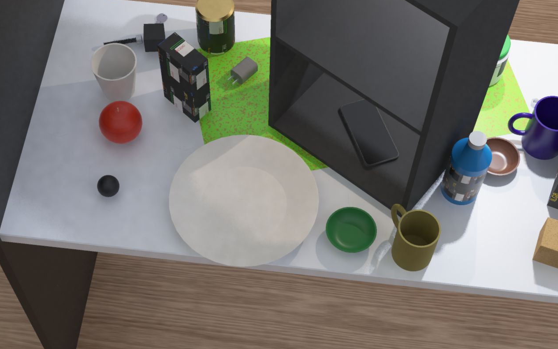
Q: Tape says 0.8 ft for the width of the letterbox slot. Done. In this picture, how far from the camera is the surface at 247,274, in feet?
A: 8.5 ft
